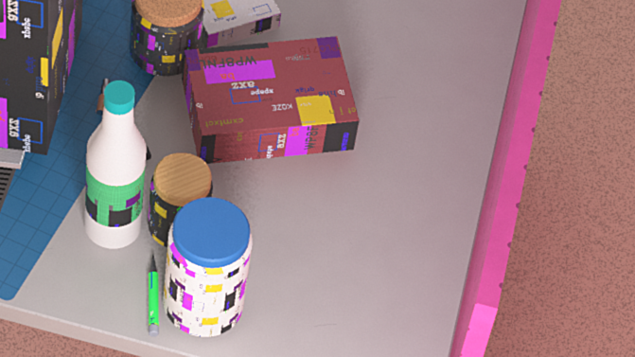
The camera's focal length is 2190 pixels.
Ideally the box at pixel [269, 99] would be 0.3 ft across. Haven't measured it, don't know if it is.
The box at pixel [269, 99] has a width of 0.4 ft.
